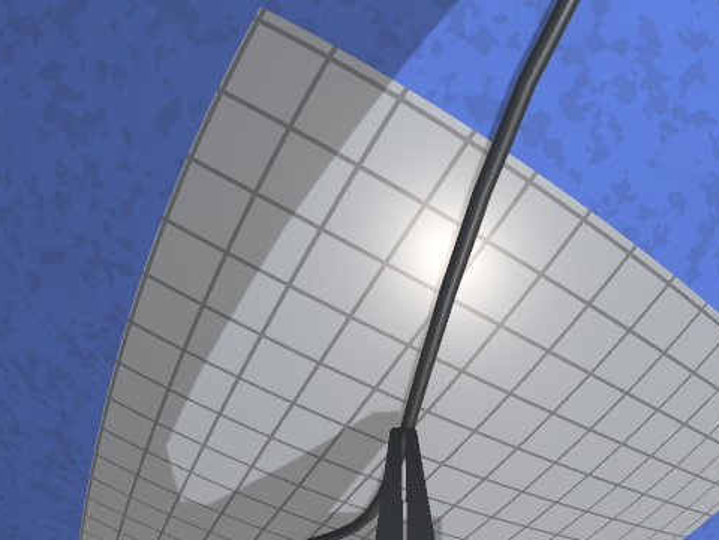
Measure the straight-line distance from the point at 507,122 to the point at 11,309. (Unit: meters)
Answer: 0.158
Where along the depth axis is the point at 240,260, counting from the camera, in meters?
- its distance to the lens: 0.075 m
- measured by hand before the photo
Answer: 0.075
